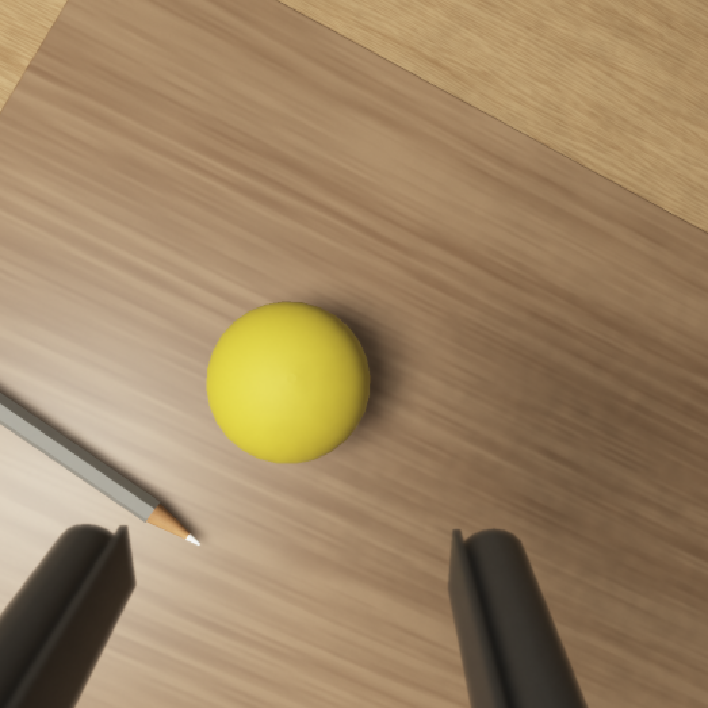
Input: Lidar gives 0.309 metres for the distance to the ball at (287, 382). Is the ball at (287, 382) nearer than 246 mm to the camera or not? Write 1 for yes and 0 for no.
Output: 0
